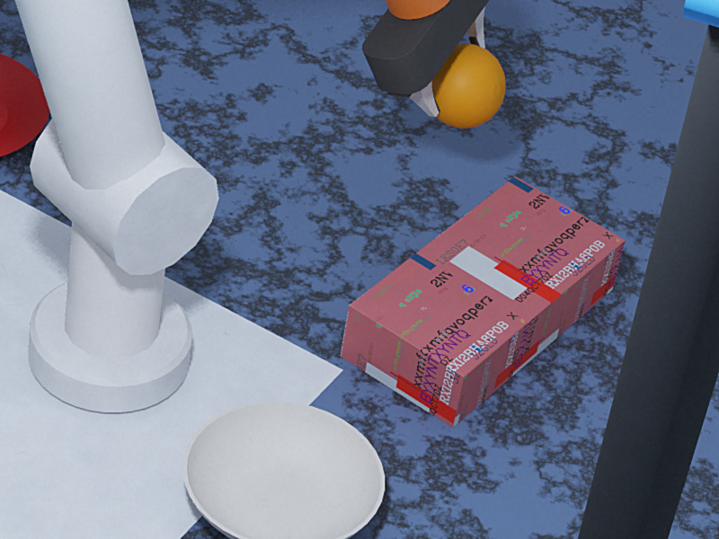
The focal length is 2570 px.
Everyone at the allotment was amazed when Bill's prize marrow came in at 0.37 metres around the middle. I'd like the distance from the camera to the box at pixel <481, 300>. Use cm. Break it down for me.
Actual span: about 12.1 cm
Opposite edges: (432, 240), (533, 357)
Span in the image = sqrt((533 - 432)^2 + (357 - 240)^2) = 155 px
Depth = focal length * actual span / span in the image = 2570 * 12.1 / 155 = 200.6 cm
